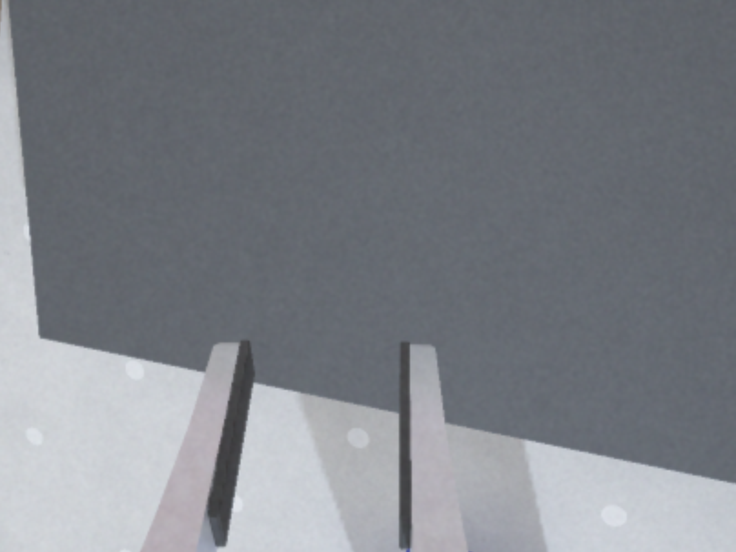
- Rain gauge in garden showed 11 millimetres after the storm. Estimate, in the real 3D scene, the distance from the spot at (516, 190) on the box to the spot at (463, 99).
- 23 millimetres
